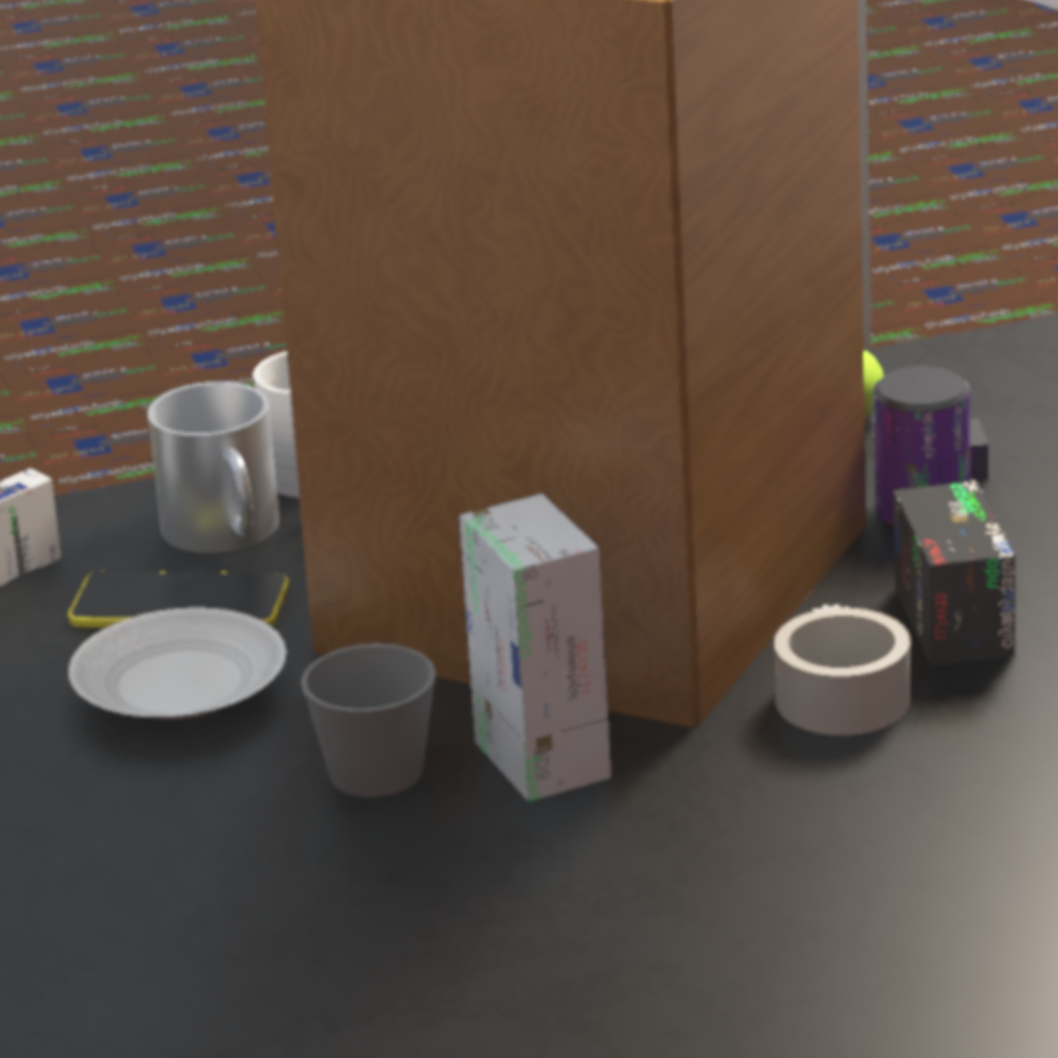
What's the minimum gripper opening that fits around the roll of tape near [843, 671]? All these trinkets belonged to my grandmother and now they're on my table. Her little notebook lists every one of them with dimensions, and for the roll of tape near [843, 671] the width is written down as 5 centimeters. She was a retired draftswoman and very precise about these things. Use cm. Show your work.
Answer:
Actual span = 5.0 cm (from the question)
Answer: 5.0 cm
